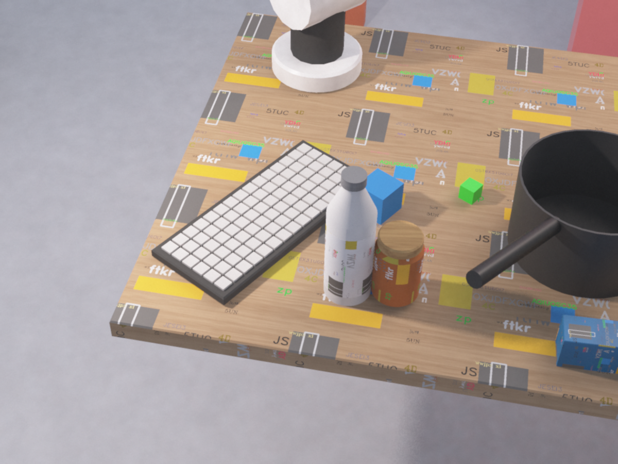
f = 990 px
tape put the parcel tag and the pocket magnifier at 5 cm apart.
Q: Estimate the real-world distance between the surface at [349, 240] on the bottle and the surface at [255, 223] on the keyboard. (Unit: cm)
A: 20.3
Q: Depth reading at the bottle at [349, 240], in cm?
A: 115.8
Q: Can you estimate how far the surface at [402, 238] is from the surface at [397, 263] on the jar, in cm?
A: 3
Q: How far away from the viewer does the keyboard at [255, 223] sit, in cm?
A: 132
